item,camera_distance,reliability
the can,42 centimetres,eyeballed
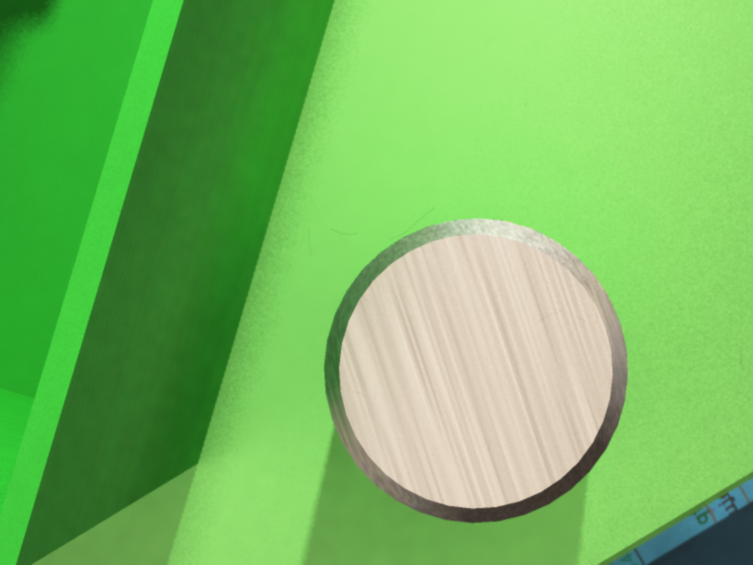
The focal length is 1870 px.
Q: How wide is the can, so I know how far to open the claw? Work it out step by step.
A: Depth ≈ 45.3 cm
Edges: (340, 302), (611, 438)
Size in the image = √((611 − 340)² + (438 − 302)²) = 303 px
Real size = depth × size in the image / focal length = 45.3 × 303 / 1870 = 7.3 cm
